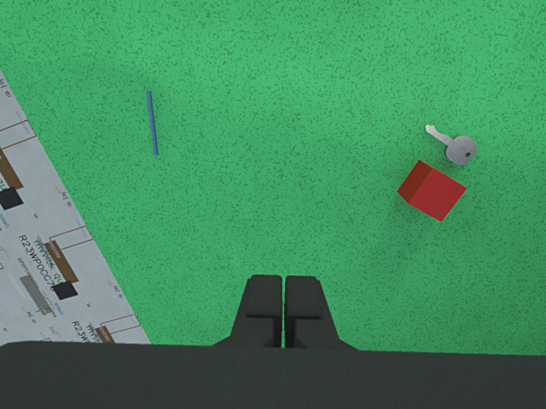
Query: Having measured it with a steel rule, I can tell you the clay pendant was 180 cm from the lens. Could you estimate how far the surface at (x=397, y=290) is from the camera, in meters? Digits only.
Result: 0.352
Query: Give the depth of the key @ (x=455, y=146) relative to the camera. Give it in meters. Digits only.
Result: 0.3
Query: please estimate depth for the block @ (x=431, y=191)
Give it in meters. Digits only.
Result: 0.284
